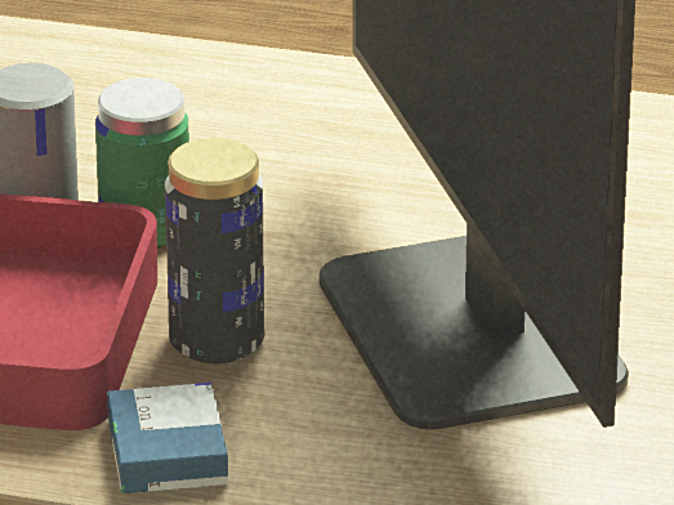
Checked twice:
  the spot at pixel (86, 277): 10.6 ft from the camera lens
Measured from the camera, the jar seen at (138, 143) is 10.5 ft away.
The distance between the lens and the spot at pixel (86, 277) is 10.6 ft.
